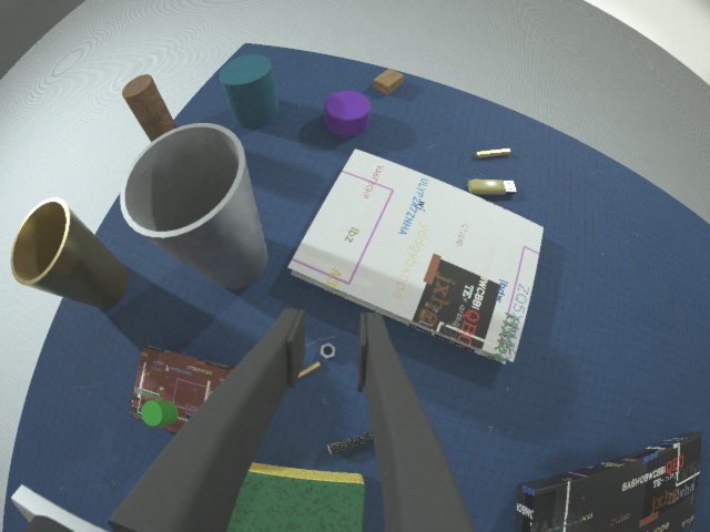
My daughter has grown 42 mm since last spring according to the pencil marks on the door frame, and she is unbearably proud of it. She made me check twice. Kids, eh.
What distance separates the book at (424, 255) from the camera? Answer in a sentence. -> The book at (424, 255) sits about 249 mm away.
